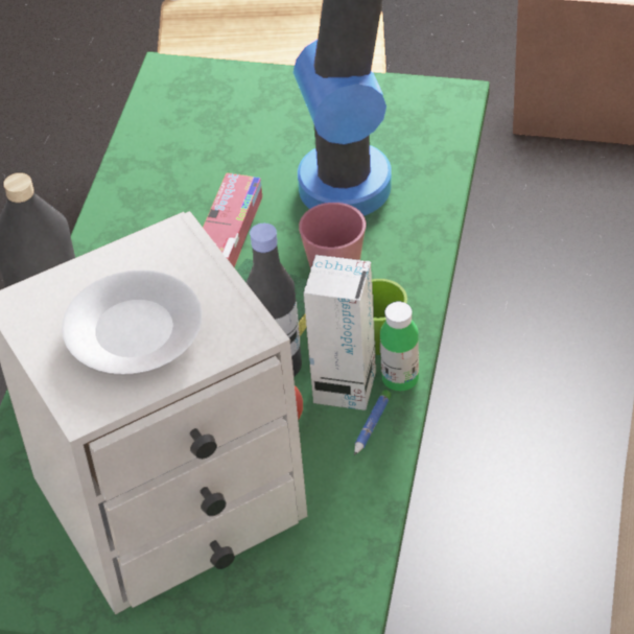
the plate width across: 0.14 m
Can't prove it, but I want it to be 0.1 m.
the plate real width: 0.14 m
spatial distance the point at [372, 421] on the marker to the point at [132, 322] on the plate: 0.4 m
